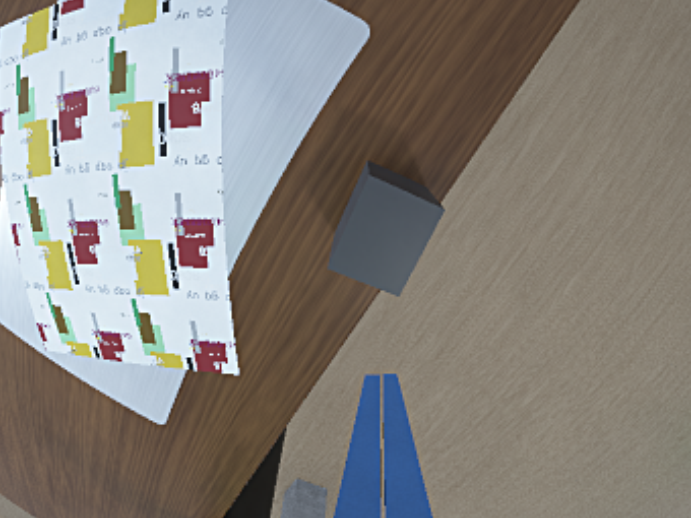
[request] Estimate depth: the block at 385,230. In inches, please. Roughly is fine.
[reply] Approx. 8 inches
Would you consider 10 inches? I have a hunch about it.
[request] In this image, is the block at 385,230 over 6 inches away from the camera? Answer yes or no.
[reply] Yes
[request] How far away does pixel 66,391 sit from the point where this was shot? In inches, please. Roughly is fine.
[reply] Approx. 13 inches
